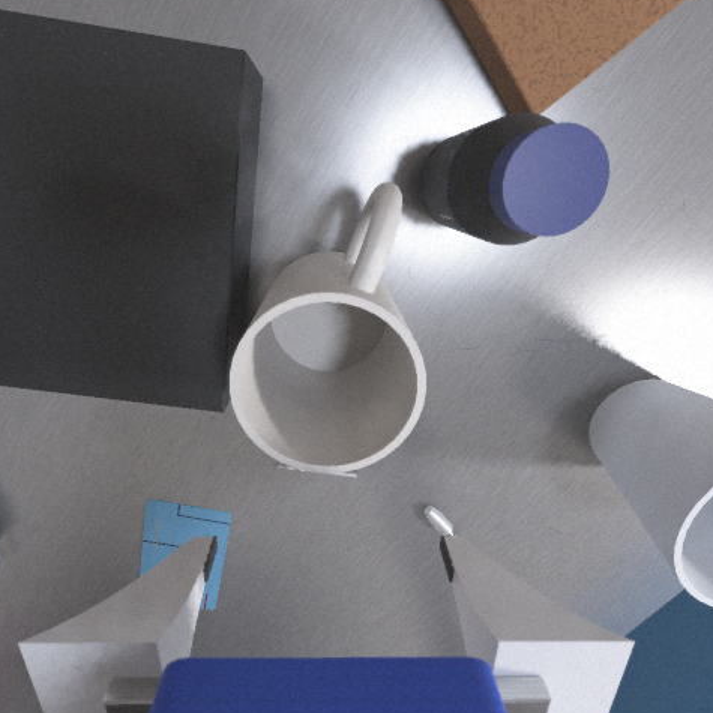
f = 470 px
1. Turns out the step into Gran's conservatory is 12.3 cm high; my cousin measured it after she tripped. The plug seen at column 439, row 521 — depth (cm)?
29.3 cm
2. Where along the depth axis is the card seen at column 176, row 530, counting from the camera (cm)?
29.5 cm
